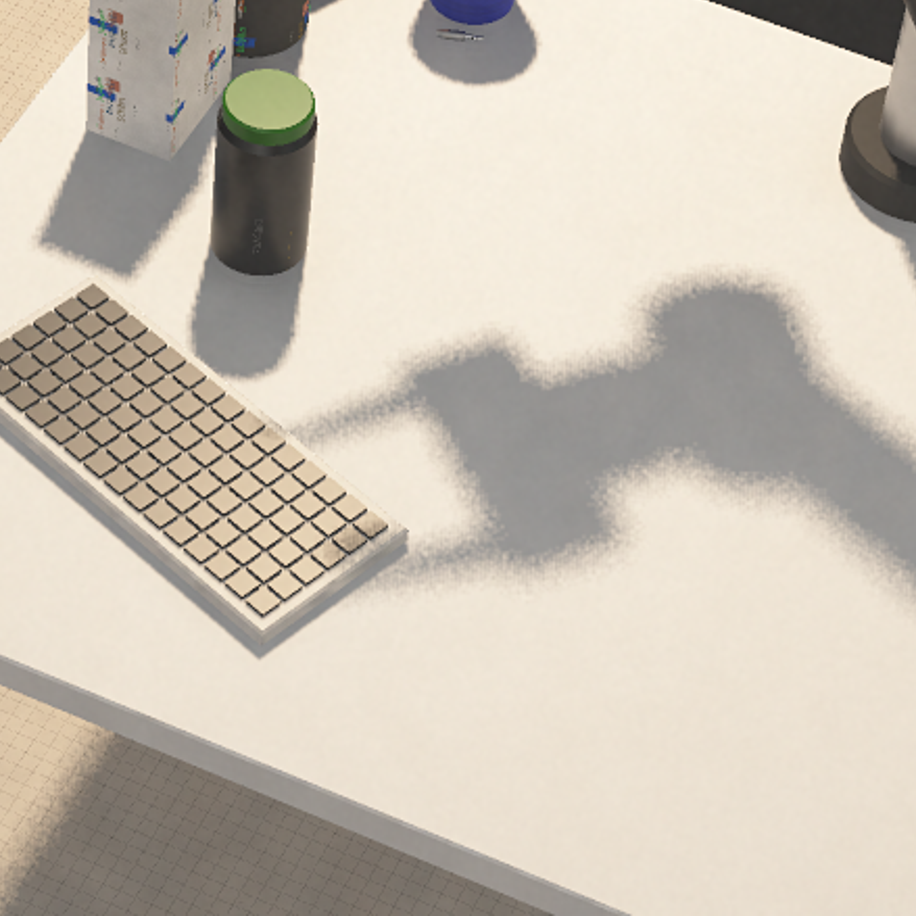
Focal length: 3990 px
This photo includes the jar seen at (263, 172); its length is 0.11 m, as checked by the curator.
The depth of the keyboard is 1.95 m.
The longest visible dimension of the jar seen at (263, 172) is 0.11 m.
